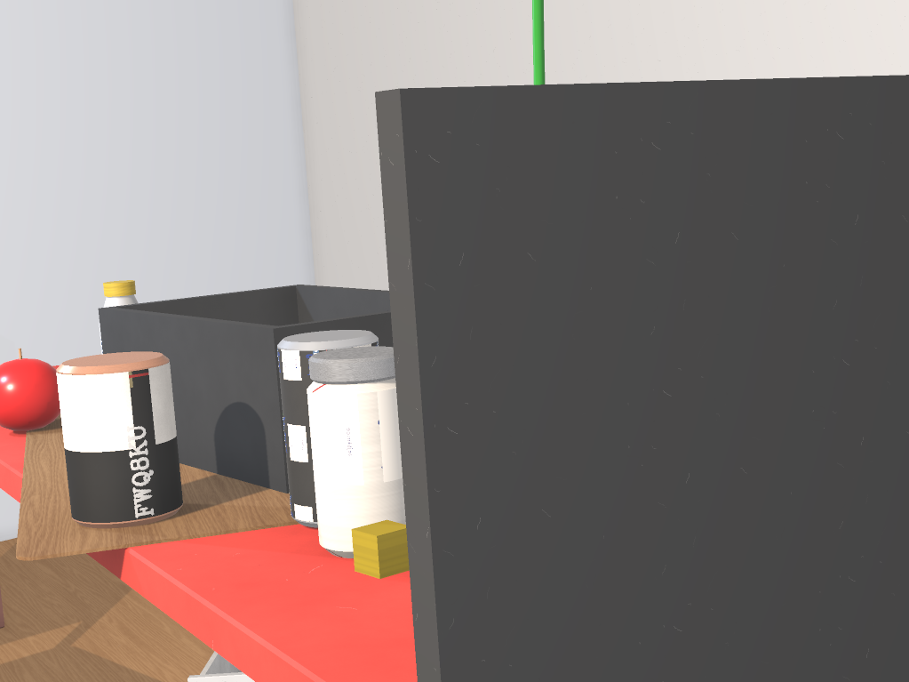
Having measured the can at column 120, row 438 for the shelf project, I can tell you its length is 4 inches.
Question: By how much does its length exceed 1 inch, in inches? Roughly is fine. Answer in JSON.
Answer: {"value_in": 3}

